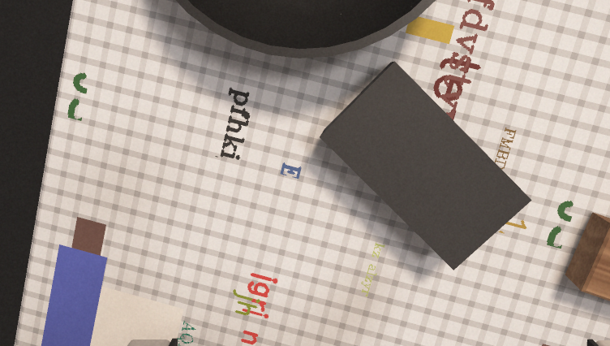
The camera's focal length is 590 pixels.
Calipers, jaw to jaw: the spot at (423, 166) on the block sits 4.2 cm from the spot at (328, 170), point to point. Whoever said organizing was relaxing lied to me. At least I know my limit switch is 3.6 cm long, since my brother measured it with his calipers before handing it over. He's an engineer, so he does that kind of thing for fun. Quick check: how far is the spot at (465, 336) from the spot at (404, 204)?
about 6.8 cm
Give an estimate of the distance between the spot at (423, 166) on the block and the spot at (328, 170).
4.2 cm
